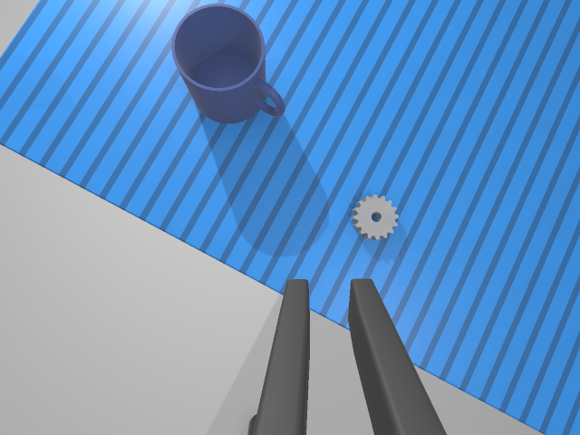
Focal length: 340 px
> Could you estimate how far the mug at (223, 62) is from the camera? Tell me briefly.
42.3 cm, roughly.
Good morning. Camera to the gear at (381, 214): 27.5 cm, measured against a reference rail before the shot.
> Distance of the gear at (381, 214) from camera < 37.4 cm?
yes
